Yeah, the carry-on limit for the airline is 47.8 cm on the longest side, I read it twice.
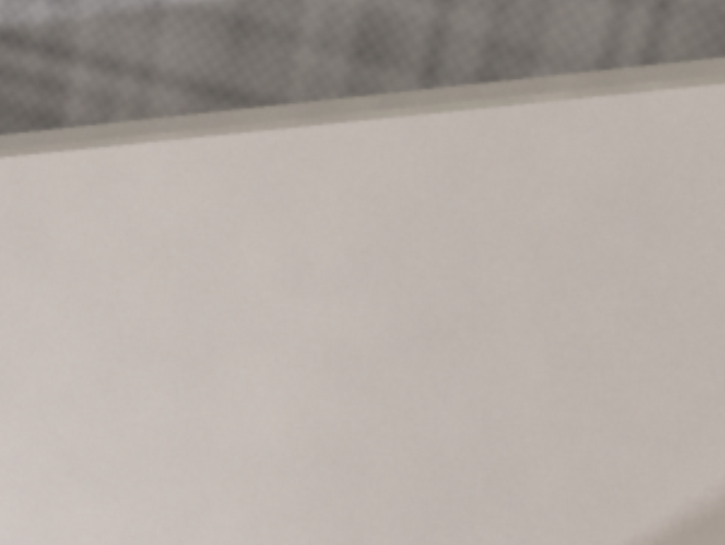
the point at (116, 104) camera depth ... 19.6 cm
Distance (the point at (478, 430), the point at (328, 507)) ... 2 cm
